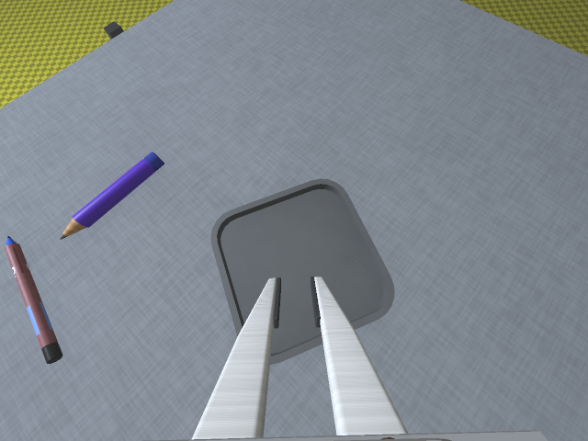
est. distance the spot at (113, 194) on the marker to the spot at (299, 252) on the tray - 7 in
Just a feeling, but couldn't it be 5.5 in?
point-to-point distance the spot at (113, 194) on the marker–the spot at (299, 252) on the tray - 7 in
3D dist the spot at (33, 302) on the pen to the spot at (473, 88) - 18.3 in
